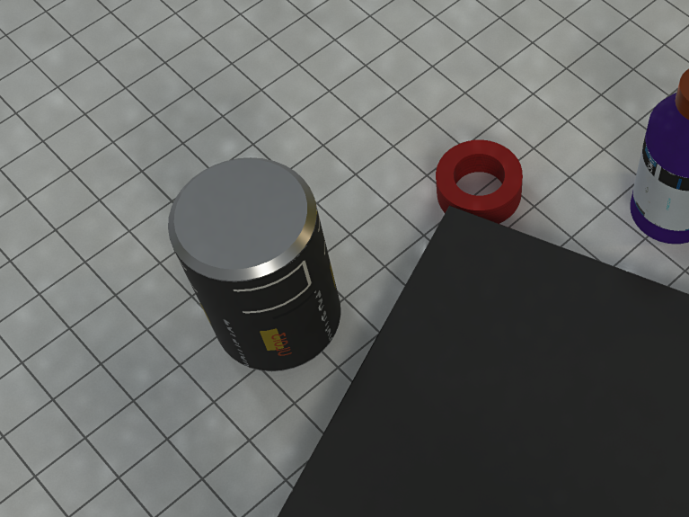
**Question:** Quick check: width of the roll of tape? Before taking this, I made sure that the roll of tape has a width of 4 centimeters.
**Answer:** 4 centimeters

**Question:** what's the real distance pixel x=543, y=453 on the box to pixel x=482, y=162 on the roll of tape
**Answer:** 15 centimeters

